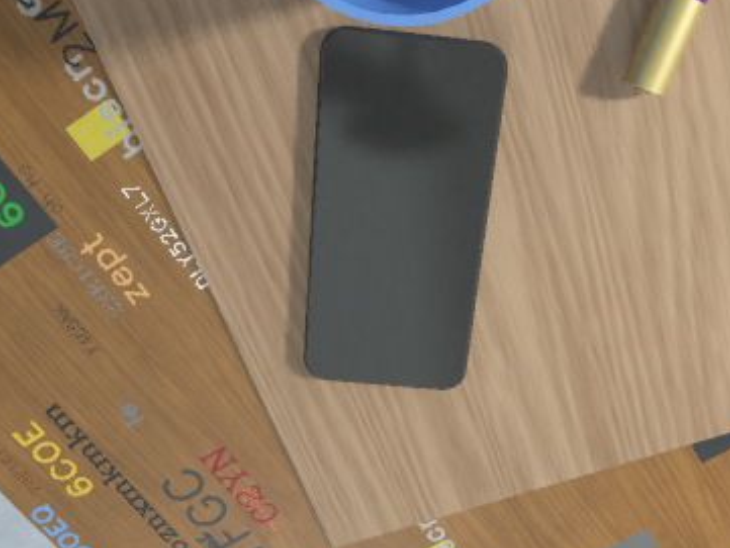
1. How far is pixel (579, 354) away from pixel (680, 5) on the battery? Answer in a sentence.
The Euclidean distance from pixel (680, 5) on the battery to pixel (579, 354) measures 15.9 cm.
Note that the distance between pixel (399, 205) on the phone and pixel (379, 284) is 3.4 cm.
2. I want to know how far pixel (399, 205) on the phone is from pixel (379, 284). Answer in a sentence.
From pixel (399, 205) on the phone to pixel (379, 284) it is 3.4 cm.
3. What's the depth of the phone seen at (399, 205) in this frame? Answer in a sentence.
The depth of the phone seen at (399, 205) is 31.1 cm.
